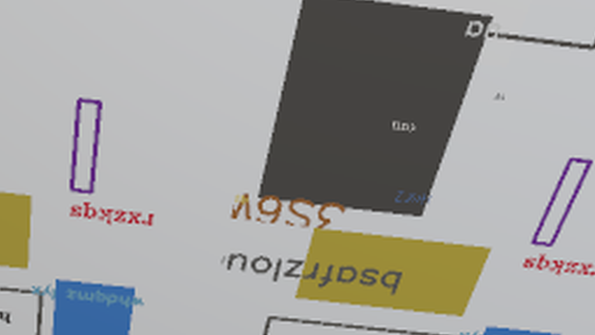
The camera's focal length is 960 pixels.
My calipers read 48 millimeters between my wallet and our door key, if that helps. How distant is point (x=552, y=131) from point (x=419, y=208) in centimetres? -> approximately 3 centimeters
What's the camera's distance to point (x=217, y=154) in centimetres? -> approximately 19.6 centimeters
